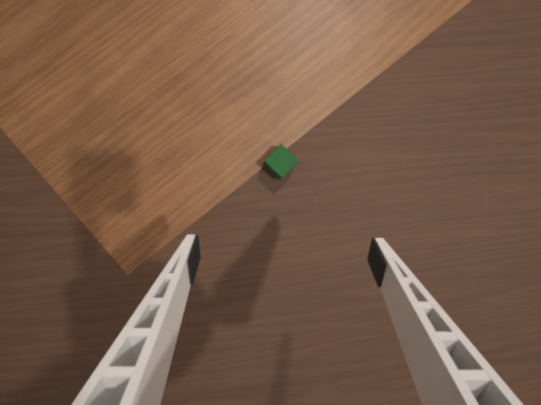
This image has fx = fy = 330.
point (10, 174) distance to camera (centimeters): 25.1
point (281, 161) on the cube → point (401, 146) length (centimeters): 10.4
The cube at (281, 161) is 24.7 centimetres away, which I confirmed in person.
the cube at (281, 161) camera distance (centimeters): 24.7
